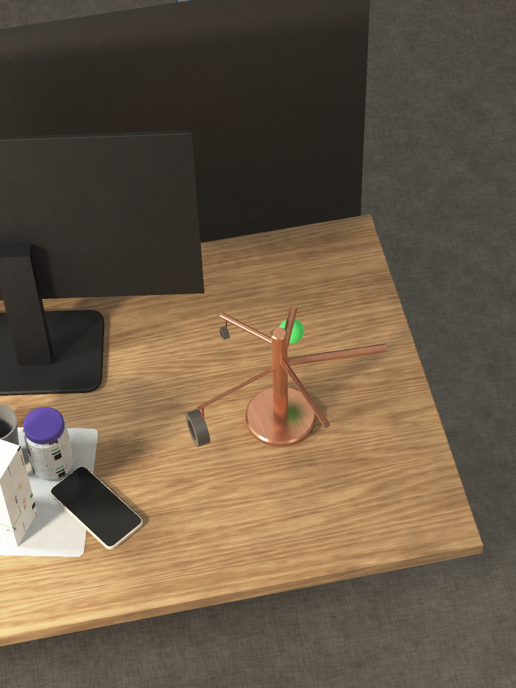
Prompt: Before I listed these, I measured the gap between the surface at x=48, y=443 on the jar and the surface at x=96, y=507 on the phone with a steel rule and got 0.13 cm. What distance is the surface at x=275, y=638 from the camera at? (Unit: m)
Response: 3.21 metres

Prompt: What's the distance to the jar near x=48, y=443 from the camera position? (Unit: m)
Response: 2.38 metres

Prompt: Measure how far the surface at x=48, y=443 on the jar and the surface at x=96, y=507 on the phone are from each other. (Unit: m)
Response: That 0.13 cm doesn't fit this picture. I'd estimate 0.13 metres.

